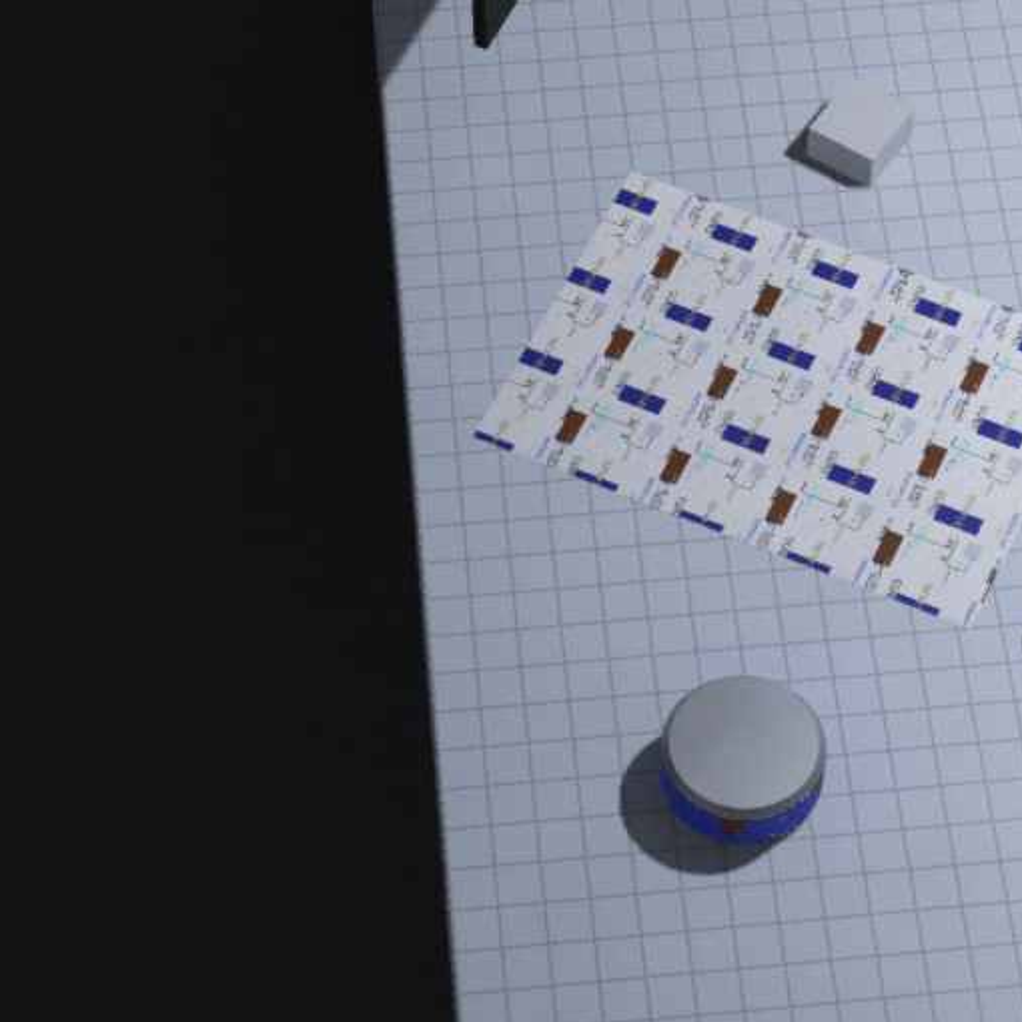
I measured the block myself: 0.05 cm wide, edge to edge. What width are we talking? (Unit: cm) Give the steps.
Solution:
0.05 cm can't be right, so I'll go by the picture.
Depth ≈ 191.7 cm
Opposite edges: (822, 112), (899, 151)
Apparent size = √((899 - 822)² + (151 - 112)²) = 86 px
Focal length ≈ 3280 px
Physical size = depth · apparent size / focal length = 191.7 · 86 / 3280 = 5.0 cm
